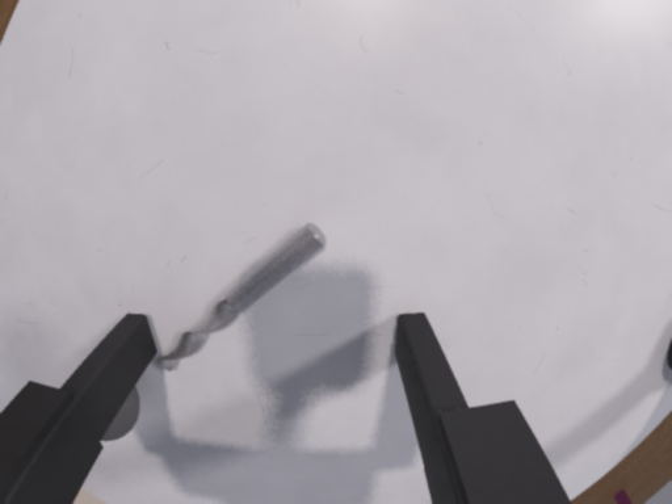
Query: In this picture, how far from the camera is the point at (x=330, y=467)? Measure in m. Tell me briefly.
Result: Roughly 0.164 m from the viewpoint.
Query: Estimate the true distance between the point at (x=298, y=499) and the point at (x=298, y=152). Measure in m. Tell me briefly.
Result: Somewhere around 0.208 m.
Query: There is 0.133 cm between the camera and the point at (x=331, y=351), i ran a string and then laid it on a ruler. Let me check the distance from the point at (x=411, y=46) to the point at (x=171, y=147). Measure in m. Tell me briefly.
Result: About 0.088 m.
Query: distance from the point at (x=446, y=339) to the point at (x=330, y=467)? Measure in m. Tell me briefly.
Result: approx 0.104 m
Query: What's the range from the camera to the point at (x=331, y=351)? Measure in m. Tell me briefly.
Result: It looks closer to 0.133 m, so I'd double-check that 0.133 cm.
